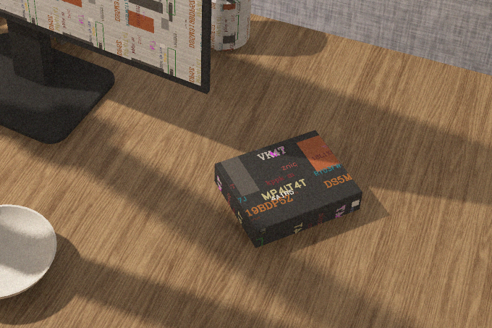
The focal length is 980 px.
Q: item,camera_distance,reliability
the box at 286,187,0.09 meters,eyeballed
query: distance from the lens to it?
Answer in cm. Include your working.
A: True size ~ 16.0 cm
Opposite edges: (230, 207), (341, 166)
Size in pixels = sqrt((341 - 230)**2 + (207 - 166)**2) = 118 px
Depth = focal length * true size / size in pixels = 980 * 16.0 / 118 = 132.9 cm
